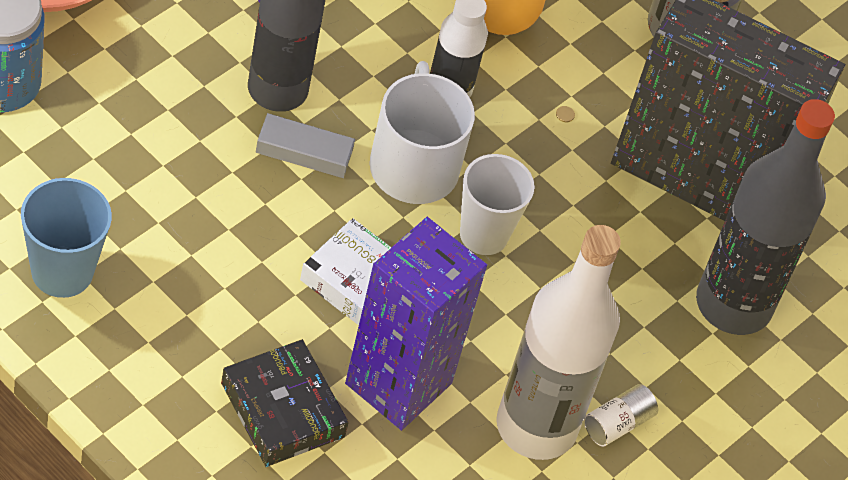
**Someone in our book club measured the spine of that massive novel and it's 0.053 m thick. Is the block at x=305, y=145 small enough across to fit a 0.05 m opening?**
yes

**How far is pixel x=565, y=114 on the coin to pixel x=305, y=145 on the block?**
The distance is about 0.27 m.

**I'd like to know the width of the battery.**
It's about 0.03 m across.

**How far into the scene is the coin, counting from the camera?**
About 2.73 m.

